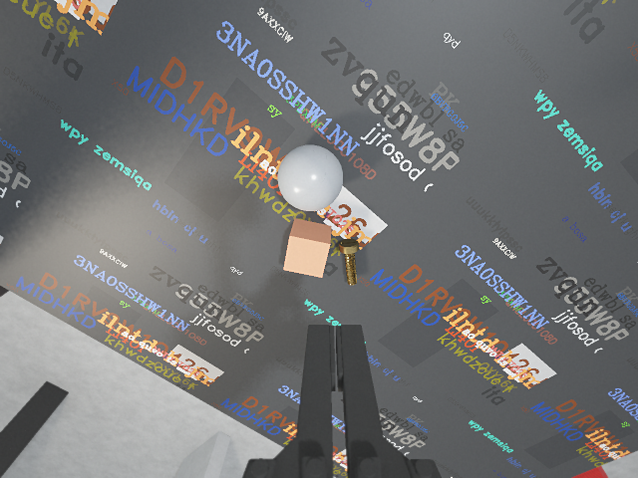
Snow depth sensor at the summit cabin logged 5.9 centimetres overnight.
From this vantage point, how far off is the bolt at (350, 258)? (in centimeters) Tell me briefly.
Maybe 27.1 centimetres.
